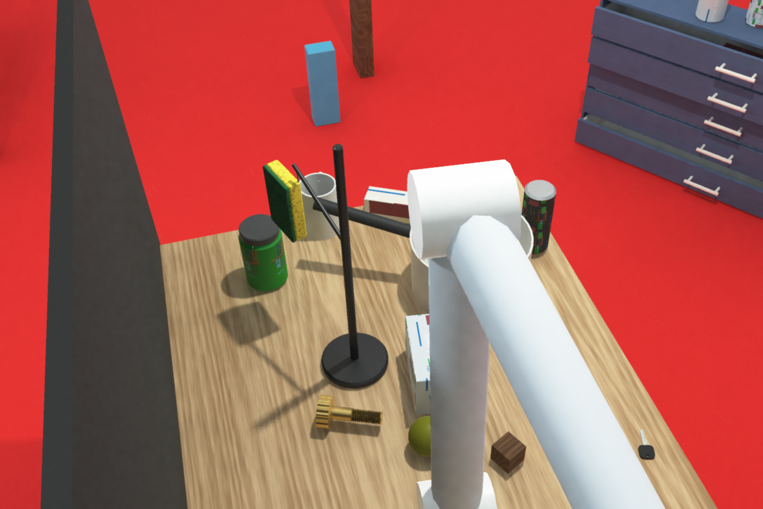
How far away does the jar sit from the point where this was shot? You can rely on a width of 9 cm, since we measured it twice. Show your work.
True size = 9.0 cm (as stated)
Opposite edges: (242, 256), (284, 248)
Size in the image = √((284 − 242)² + (256 − 248)²) = 43 px
Focal length ≈ 840 px
Distance from the camera = focal length × true size / size in the image = 840 × 9.0 / 43 = 175.8 cm
